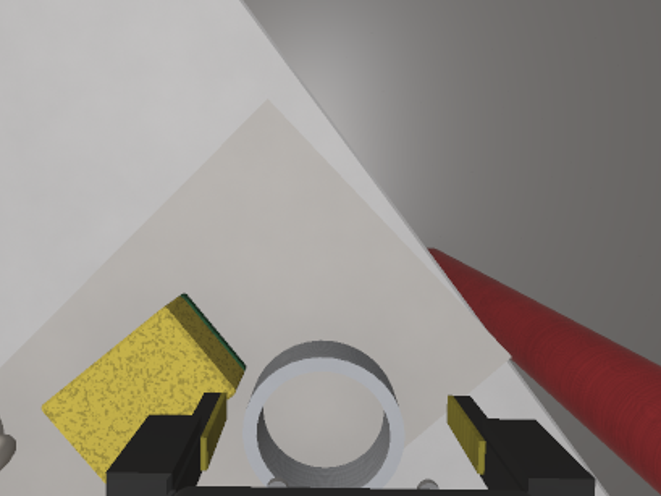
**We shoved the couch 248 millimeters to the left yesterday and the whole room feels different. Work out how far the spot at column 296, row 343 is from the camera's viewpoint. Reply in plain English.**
Relative to the camera, the spot at column 296, row 343 sits at a depth of 238 millimeters.

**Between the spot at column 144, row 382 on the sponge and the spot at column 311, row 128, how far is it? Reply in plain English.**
A straight line from the spot at column 144, row 382 on the sponge to the spot at column 311, row 128 would be 171 millimeters long.

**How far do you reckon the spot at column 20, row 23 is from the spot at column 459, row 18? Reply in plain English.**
Taking depth into account, the spot at column 20, row 23 and the spot at column 459, row 18 are 1040 millimeters apart.

